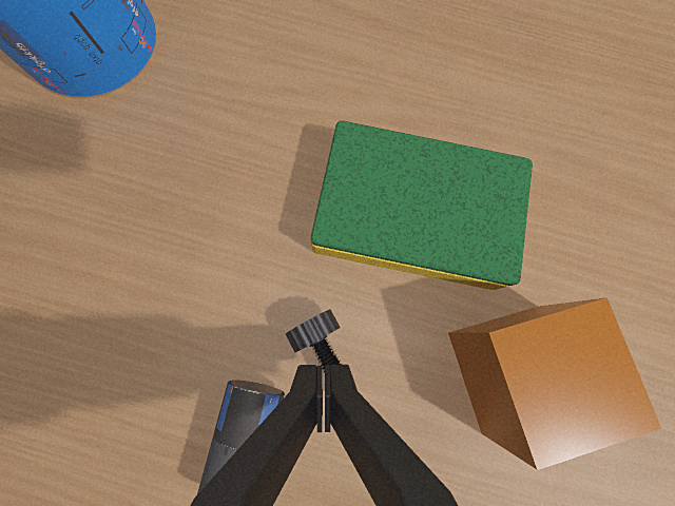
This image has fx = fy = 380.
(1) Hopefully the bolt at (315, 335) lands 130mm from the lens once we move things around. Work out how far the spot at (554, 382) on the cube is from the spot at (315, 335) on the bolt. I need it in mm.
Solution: 94
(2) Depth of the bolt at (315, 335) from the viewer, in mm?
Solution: 167
